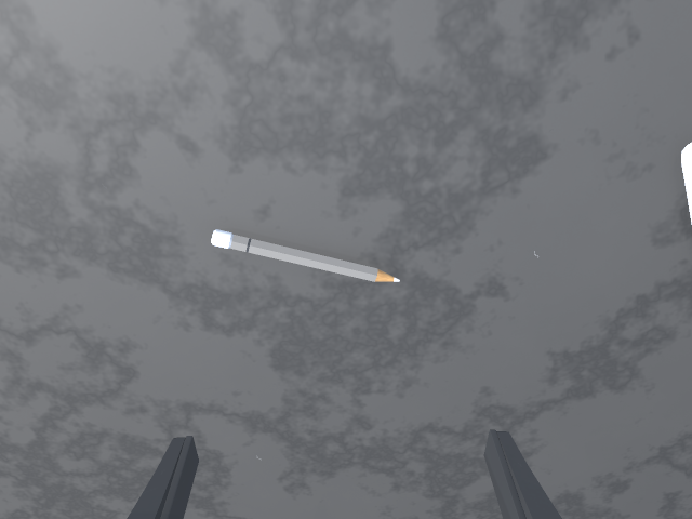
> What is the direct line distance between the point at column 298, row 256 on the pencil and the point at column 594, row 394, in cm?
19.3
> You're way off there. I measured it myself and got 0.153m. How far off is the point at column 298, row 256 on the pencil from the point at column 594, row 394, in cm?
15.3
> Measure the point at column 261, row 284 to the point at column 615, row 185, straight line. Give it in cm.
13.3
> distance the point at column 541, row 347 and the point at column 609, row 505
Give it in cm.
13.2
